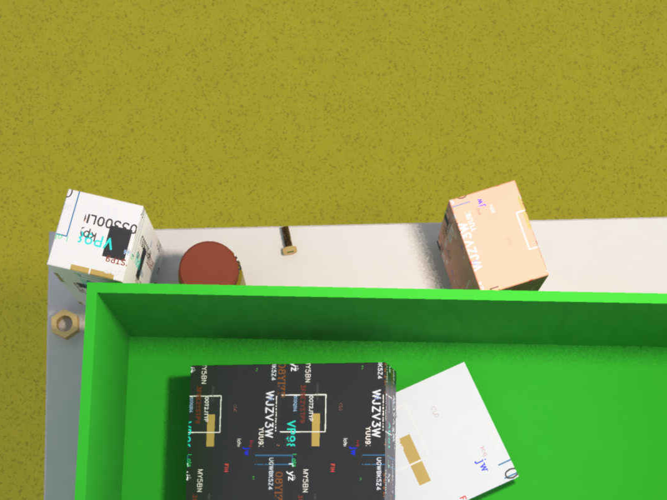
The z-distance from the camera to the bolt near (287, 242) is 1.51 m.
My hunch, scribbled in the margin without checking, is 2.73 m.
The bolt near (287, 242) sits 1.51 m from the camera.
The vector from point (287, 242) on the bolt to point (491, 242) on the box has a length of 0.25 m.
